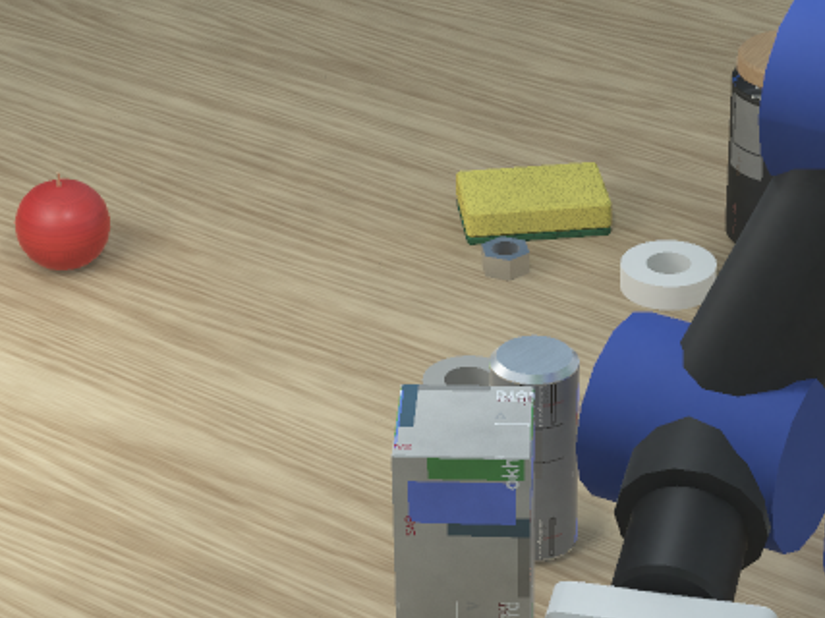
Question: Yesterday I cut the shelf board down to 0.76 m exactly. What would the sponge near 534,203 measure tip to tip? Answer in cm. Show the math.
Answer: Depth ≈ 199.5 cm
Edge pixels: (459, 208), (607, 198)
Apparent size = √((607 - 459)² + (208 - 198)²) = 148 px
Focal length ≈ 2720 px
Physical size = depth · apparent size / focal length = 199.5 · 148 / 2720 = 10.9 cm
